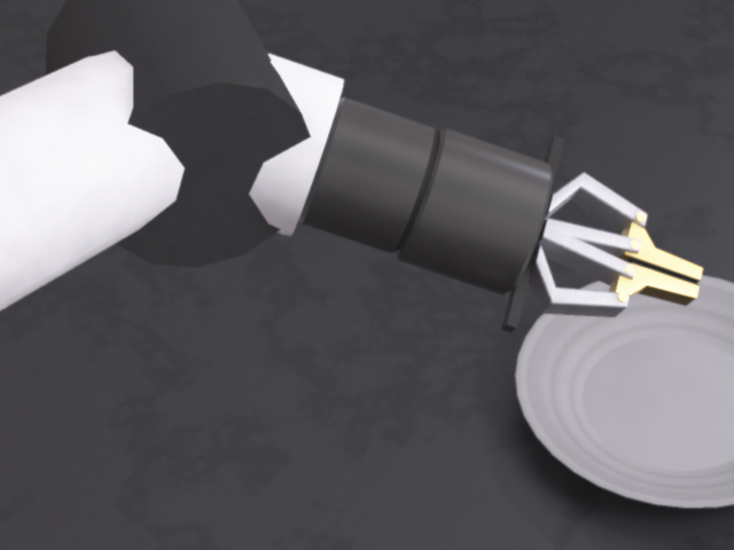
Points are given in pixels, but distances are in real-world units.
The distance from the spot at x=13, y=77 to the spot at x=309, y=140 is 700 millimetres.
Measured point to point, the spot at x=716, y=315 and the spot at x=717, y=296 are 14 millimetres apart.
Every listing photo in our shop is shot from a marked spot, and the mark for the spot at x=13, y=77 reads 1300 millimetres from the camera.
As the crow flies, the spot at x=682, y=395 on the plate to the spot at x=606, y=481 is 105 millimetres.
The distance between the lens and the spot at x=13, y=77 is 1300 millimetres.
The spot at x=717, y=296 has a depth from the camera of 1047 millimetres.
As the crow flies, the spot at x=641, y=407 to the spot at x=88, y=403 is 362 millimetres.
